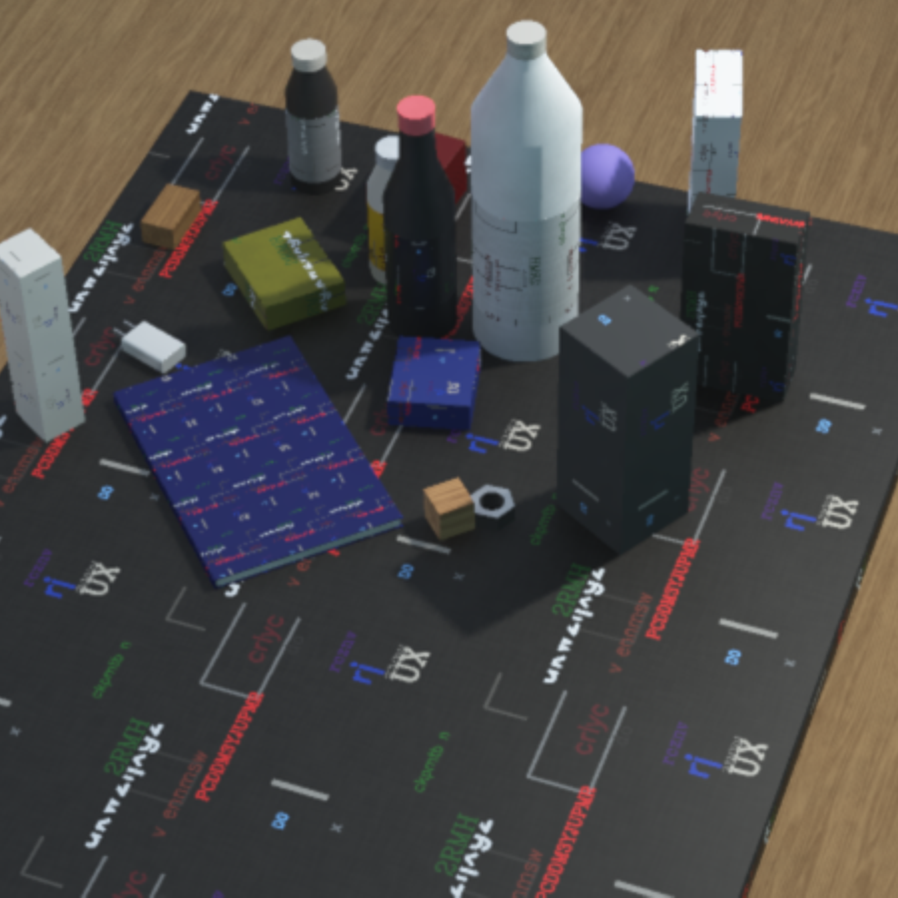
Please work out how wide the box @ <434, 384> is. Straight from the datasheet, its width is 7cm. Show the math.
Real size ≈ 7.0 cm (as stated)
No estimate is needed, so the answer is 7.0 cm.
